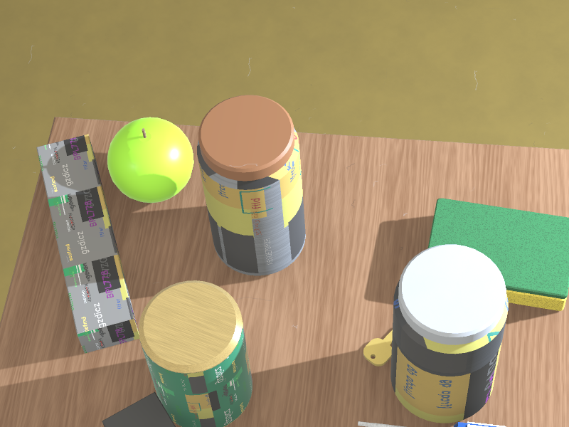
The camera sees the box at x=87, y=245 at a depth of 1043 mm.
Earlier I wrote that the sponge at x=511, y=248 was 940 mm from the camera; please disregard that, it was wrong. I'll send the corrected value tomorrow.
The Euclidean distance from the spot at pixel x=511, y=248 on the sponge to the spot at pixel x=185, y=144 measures 280 mm.
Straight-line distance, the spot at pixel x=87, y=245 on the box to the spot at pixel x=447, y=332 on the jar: 328 mm.
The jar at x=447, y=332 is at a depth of 863 mm.
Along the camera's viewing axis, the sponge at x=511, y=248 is 1030 mm out.
